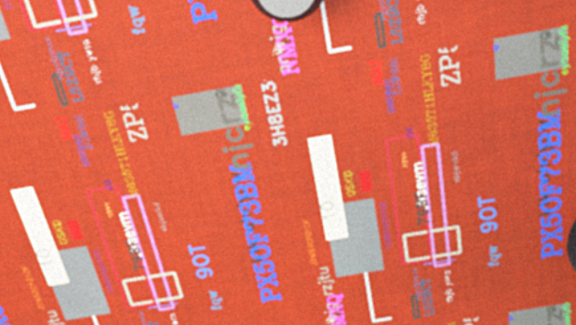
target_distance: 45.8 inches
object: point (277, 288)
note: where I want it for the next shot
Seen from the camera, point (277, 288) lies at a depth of 19.7 inches.
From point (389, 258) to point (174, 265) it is 6.8 inches.
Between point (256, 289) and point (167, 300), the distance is 2.9 inches.
